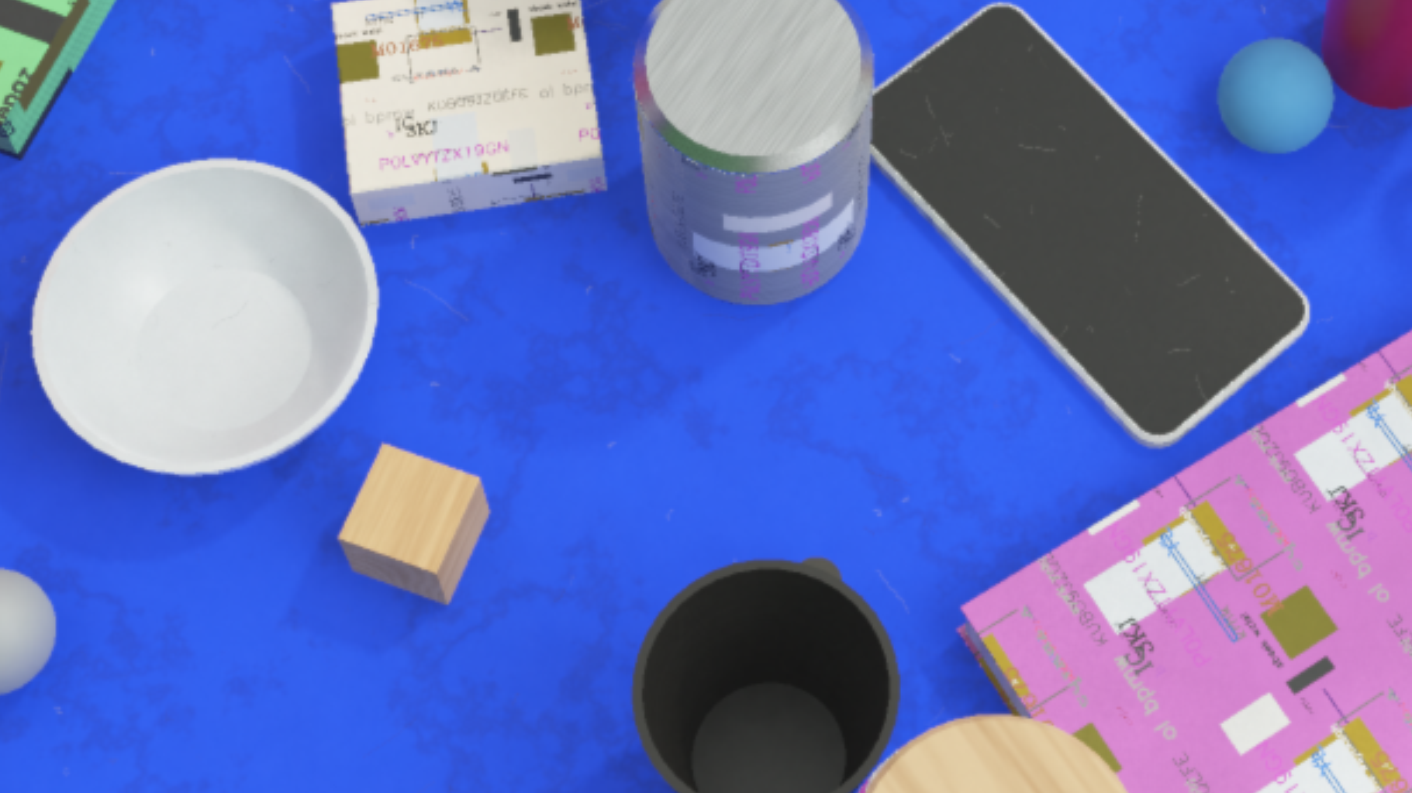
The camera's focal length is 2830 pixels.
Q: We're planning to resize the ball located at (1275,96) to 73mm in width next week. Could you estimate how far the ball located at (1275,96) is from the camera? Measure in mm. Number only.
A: 956
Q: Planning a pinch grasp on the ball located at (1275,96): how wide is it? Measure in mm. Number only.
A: 39
